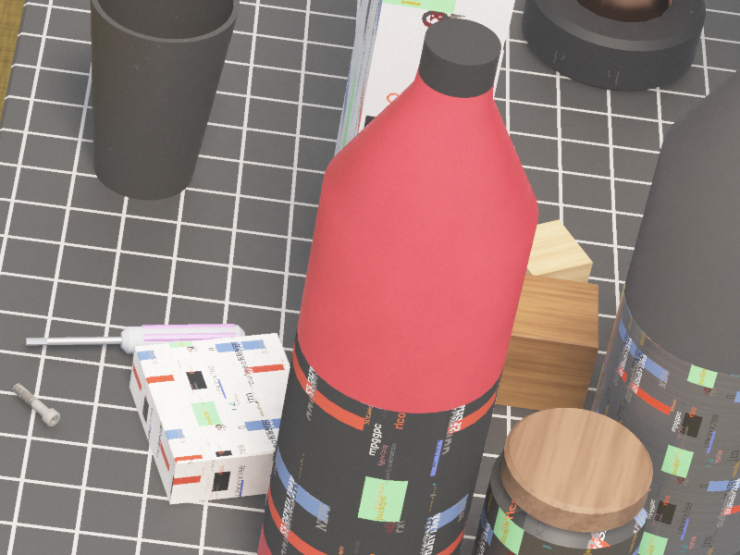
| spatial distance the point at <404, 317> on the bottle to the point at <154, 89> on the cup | 0.34 m |
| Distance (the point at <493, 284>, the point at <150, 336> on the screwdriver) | 0.3 m |
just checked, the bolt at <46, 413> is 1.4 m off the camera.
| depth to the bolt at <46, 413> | 1.4 m |
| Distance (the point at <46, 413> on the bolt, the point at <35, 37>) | 0.29 m |
